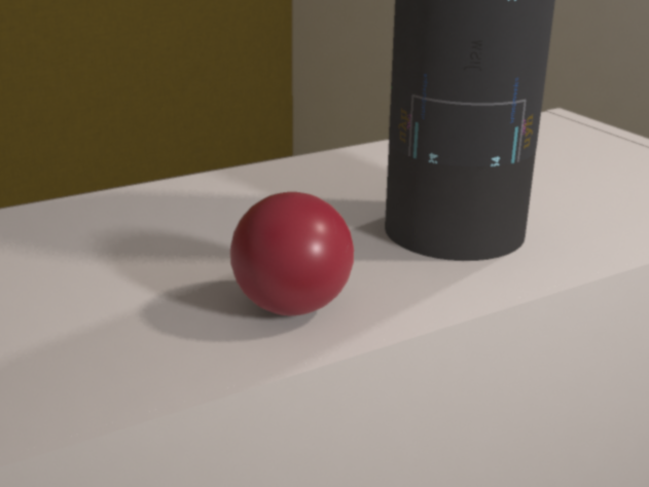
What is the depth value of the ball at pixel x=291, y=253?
10.6 inches

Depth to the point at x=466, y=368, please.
11.9 inches

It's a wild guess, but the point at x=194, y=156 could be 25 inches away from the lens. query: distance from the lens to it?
140.5 inches

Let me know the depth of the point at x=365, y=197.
15.6 inches

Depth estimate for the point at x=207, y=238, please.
13.9 inches

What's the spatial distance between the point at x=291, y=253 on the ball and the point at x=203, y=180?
6.1 inches

